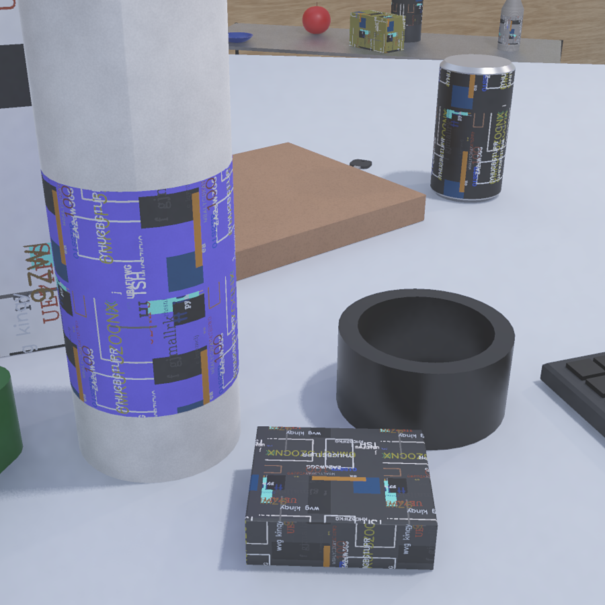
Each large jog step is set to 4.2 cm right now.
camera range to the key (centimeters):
87.8
